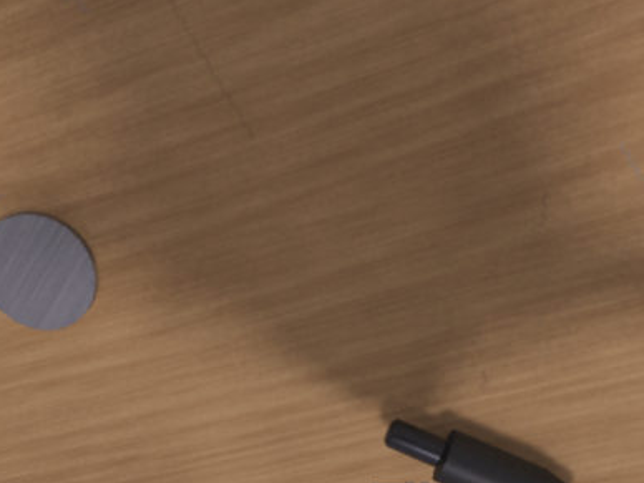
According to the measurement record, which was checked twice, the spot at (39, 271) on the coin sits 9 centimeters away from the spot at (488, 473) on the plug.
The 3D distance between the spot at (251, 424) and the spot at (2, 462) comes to 5.5 centimeters.
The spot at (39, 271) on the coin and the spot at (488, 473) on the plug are 9 centimeters apart.
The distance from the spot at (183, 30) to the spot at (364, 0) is 3.1 centimeters.
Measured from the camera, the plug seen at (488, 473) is 15.5 centimeters away.
